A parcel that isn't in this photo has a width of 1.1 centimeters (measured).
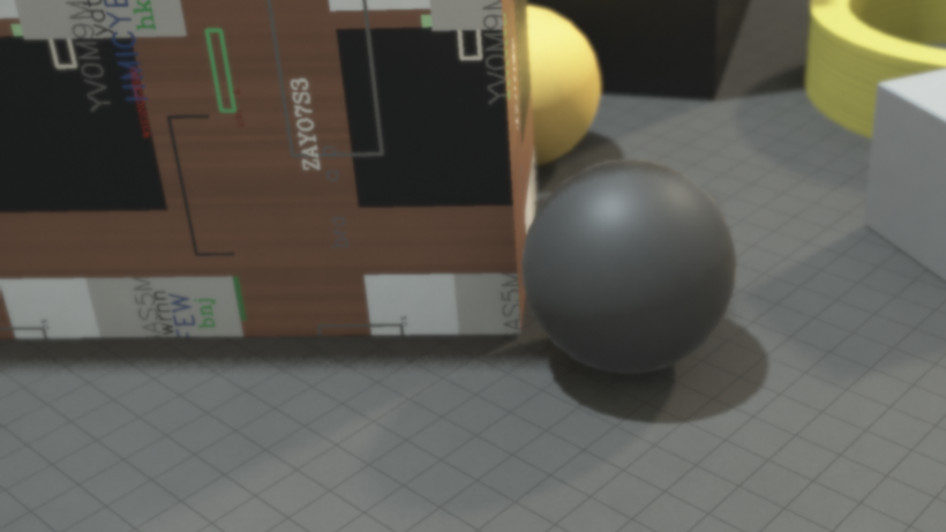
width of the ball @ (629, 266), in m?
0.038 meters

